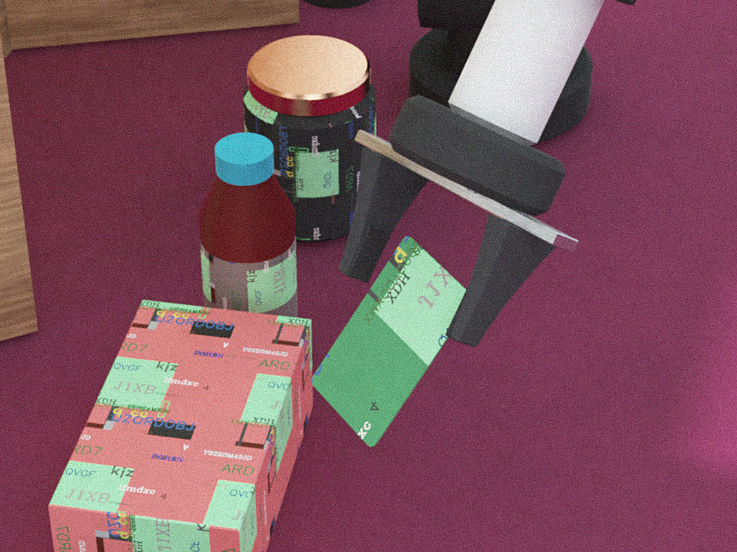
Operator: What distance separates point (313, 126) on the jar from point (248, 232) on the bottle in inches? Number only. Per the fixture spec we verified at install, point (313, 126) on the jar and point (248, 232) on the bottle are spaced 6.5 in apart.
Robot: 6.5
